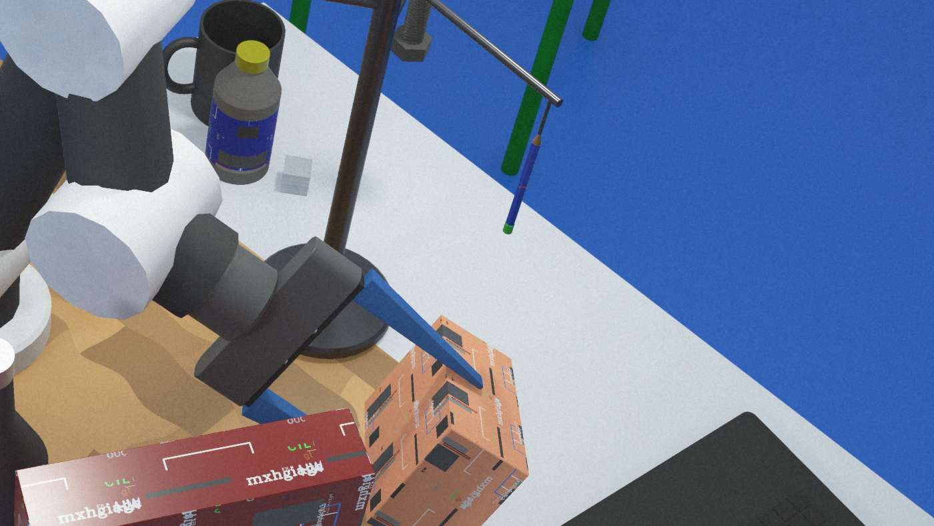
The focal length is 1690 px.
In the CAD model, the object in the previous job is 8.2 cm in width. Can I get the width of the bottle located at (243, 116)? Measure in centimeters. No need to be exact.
6 cm
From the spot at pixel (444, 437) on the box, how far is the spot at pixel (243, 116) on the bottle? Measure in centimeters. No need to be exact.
47 cm
